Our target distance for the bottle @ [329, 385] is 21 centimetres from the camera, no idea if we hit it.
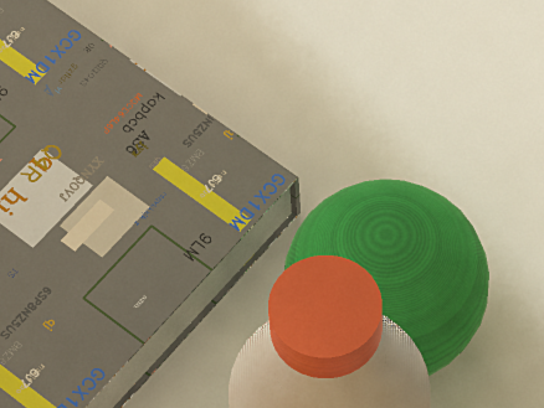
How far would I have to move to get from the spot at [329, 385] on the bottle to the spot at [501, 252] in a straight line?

20.9 centimetres

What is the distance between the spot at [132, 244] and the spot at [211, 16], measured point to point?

11.1 centimetres

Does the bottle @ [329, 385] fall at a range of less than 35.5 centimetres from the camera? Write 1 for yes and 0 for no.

0

